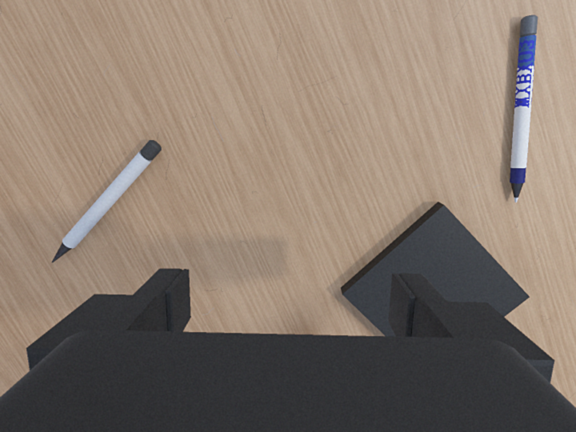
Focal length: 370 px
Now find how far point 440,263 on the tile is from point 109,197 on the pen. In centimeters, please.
18.8 cm
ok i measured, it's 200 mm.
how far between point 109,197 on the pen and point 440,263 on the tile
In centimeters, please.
20 cm
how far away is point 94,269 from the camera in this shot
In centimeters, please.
23.8 cm
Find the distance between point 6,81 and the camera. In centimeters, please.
21.2 cm
